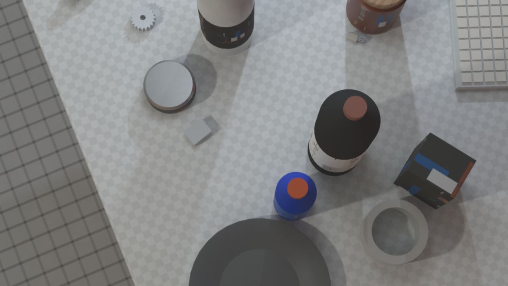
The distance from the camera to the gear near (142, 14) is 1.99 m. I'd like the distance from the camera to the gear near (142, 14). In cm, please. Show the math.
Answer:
Distance from the camera = 199.0 cm (given)
So the depth is 199.0 cm.
